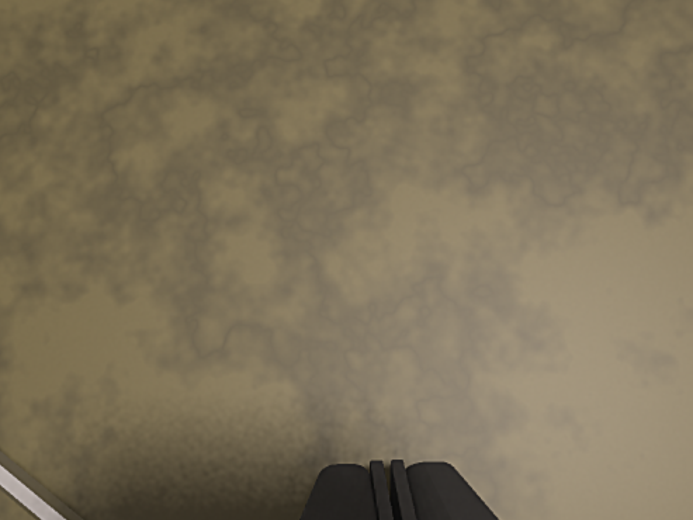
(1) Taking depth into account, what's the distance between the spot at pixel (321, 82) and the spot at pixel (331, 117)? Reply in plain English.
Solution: Looks like 0.6 centimeters.
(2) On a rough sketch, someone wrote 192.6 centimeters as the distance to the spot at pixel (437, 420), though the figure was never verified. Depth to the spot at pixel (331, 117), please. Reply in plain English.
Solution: Looks like 11.9 centimeters.
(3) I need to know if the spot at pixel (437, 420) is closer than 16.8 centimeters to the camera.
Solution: yes
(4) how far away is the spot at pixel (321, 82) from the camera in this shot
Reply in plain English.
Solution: I'd say 12 centimeters.
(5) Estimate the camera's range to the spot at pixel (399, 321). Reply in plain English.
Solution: It's roughly 11.1 centimeters from the lens.
